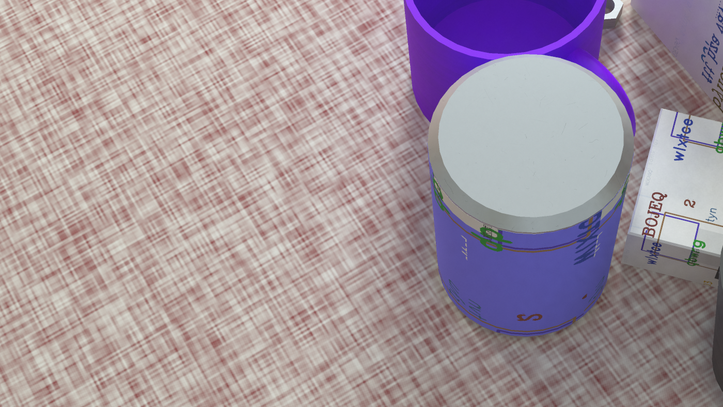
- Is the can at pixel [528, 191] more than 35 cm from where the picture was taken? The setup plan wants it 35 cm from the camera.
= yes
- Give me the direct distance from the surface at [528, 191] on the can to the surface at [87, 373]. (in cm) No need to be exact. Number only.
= 22
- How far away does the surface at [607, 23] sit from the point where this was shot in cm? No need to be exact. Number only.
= 60
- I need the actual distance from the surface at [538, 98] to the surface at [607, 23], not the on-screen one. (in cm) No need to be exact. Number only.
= 15
